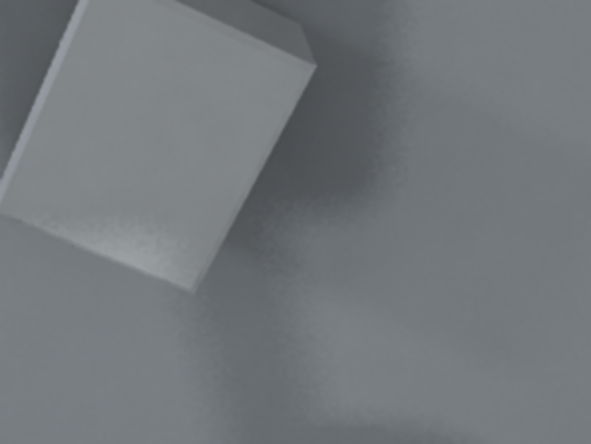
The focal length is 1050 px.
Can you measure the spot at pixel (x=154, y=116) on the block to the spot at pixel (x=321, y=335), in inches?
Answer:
2.1 inches
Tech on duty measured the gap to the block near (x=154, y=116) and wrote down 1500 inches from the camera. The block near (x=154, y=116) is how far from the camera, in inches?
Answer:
That 1500 inches doesn't fit this picture. I'd estimate 4.7 inches.
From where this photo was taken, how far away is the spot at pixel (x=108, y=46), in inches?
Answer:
4.6 inches
